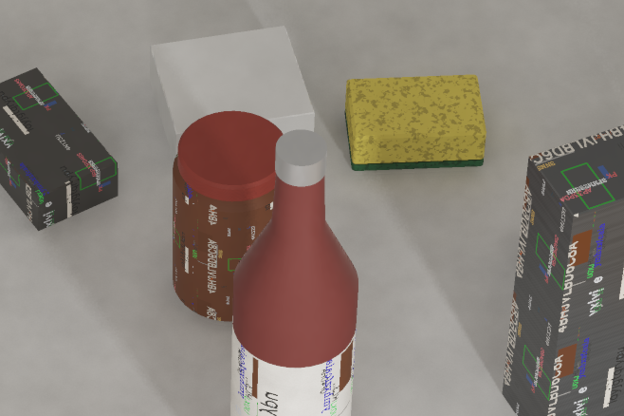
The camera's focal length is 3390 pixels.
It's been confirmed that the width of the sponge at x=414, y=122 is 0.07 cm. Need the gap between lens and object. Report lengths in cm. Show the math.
0.07 cm can't be right, so I'll go by the picture.
Actual size ≈ 6.6 cm
Opposite edges: (414, 77), (417, 168)
Size in the image = √((417 − 414)² + (168 − 77)²) = 91 px
Depth = focal length × actual size ÷ size in the image = 3390 × 6.6 ÷ 91 = 245.9 cm
